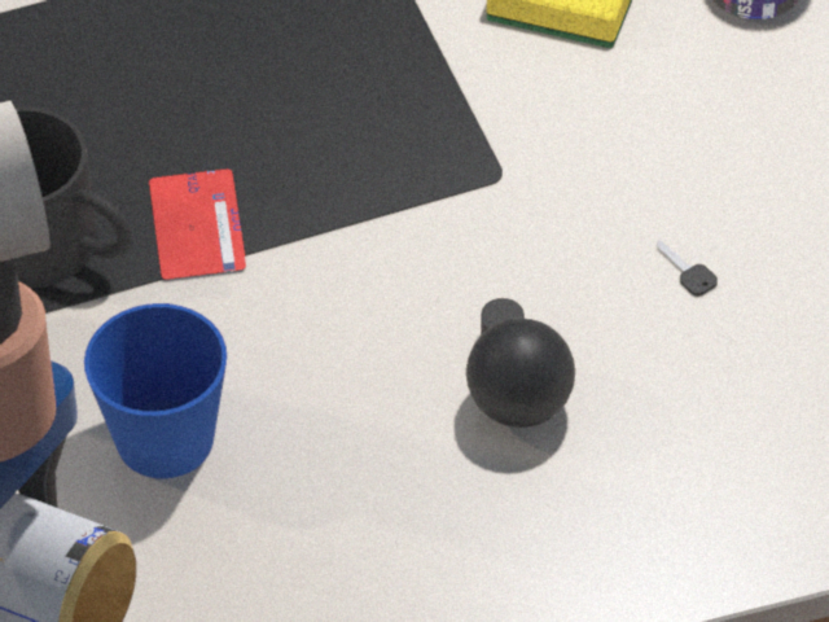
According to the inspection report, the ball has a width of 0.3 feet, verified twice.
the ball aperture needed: 0.3 feet
